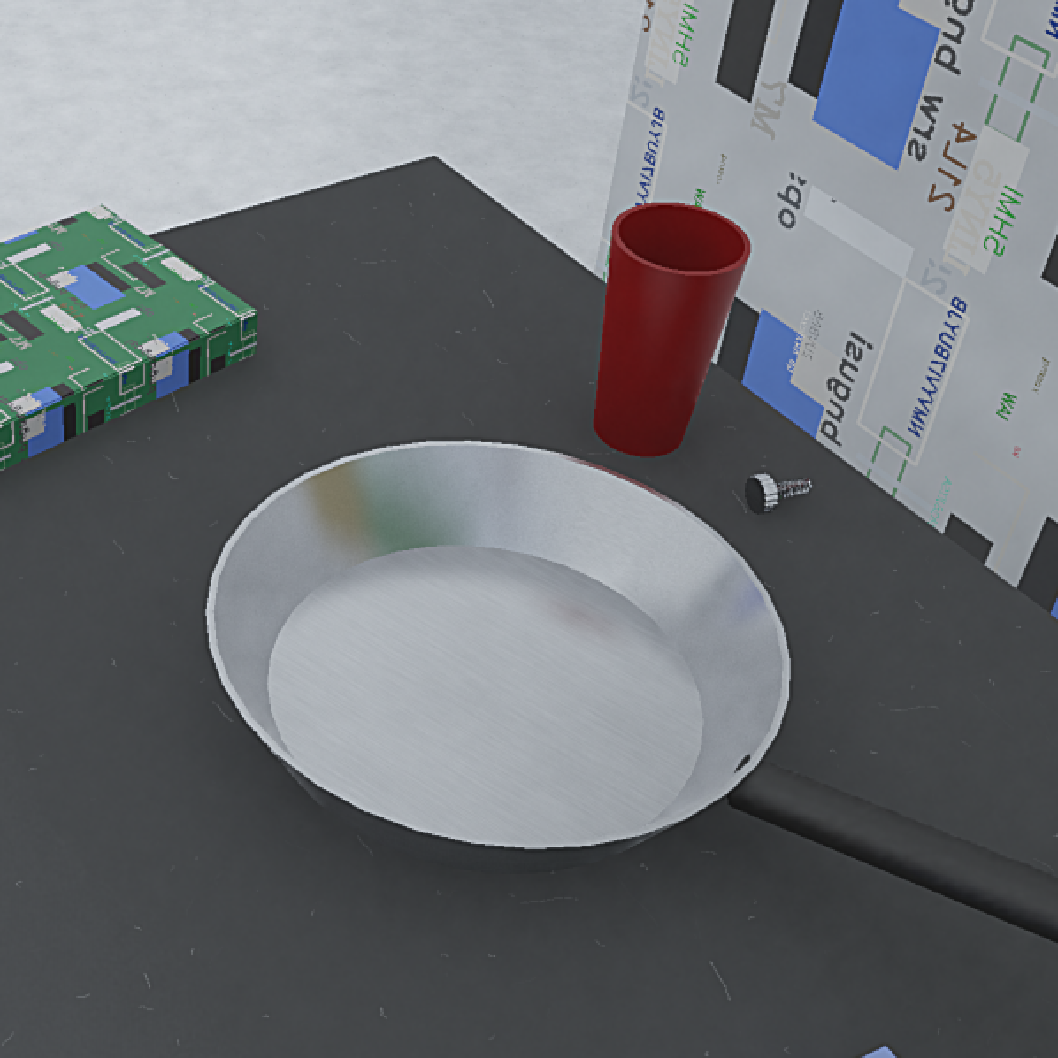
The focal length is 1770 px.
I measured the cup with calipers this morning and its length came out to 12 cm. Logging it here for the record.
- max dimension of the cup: 12 cm.
